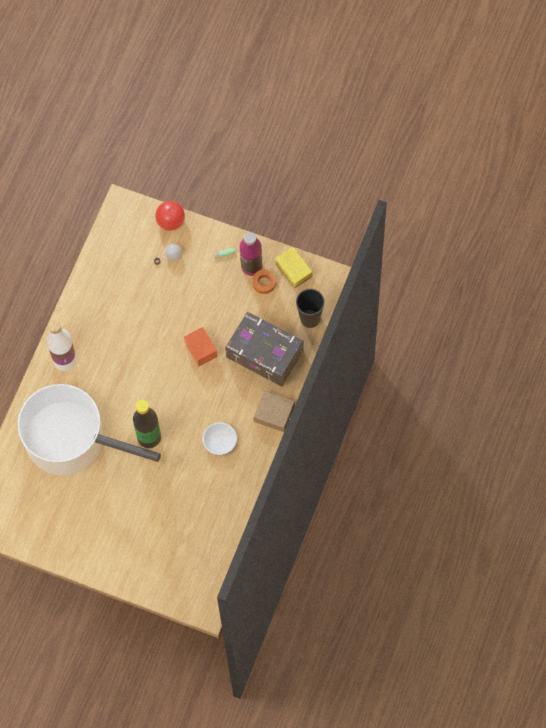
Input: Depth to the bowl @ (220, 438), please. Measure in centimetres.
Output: It's 524 cm away.
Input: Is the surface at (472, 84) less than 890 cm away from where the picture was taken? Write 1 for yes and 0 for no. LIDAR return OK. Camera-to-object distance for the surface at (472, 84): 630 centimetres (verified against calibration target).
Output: 1
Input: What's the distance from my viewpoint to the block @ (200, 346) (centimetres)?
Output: That's 530 cm.
